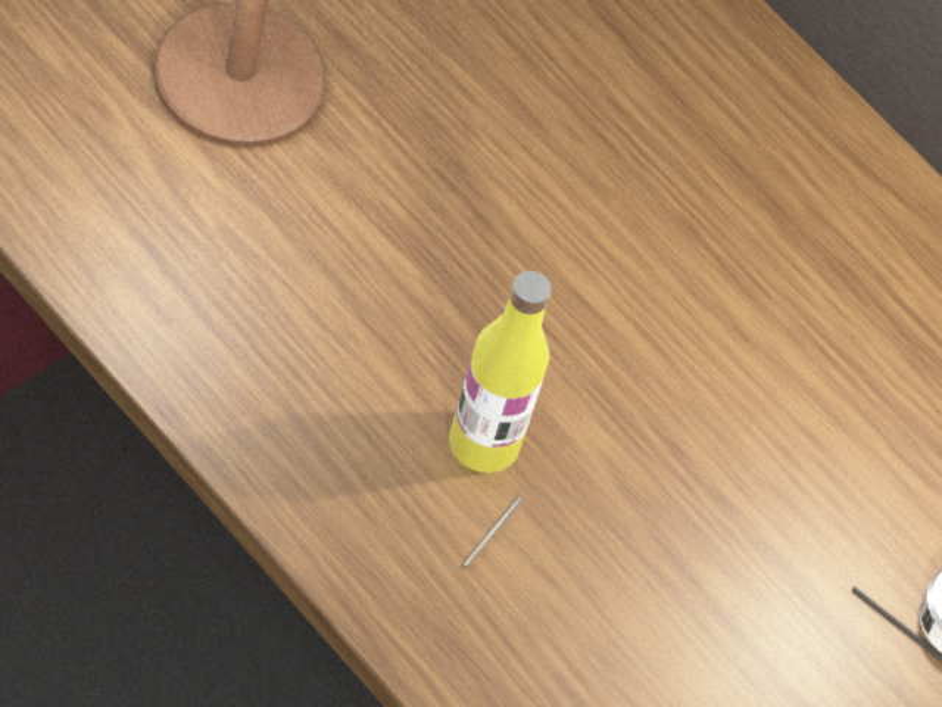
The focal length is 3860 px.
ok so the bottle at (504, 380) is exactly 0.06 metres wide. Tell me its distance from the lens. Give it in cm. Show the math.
Actual size = 6.0 cm, as given
Endpoints: (472, 360), (541, 382)
Apparent size = √((541 - 472)² + (382 - 360)²) = 72 px
Distance = focal length × actual size / apparent size = 3860 × 6.0 / 72 = 321.7 cm
